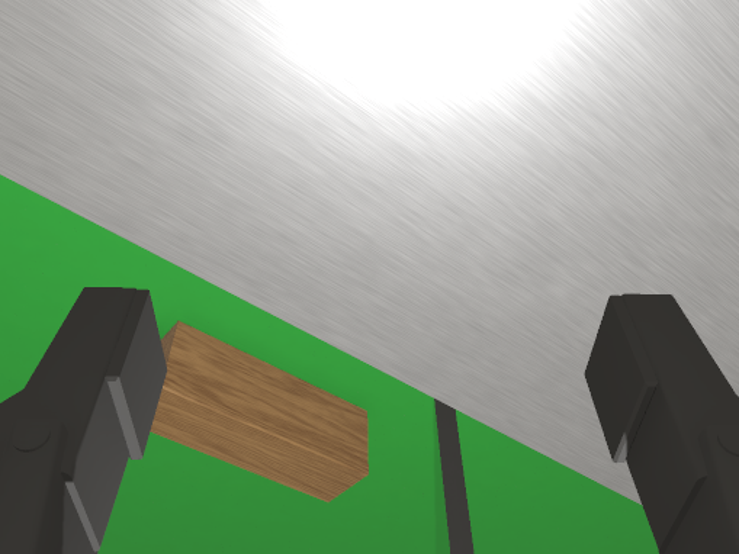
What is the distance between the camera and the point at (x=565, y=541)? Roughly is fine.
255 cm

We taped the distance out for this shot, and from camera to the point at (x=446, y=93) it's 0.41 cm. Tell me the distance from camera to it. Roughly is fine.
0.41 cm can't be right. It looks like about 48 cm.

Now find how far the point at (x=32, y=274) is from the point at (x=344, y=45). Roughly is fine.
142 cm

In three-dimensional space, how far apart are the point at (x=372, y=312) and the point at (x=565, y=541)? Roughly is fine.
225 cm

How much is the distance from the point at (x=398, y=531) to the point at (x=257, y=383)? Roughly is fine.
100 cm

